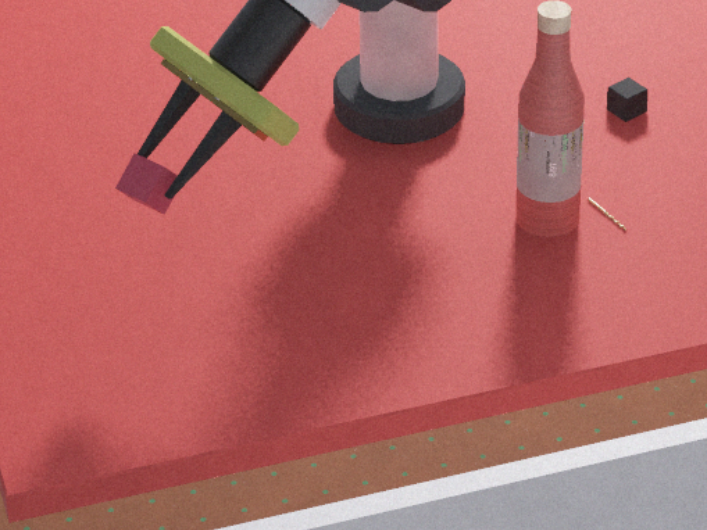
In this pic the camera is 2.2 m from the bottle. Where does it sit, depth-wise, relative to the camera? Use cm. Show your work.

Distance from the camera = 220.0 cm (given)
So the depth is 220.0 cm.
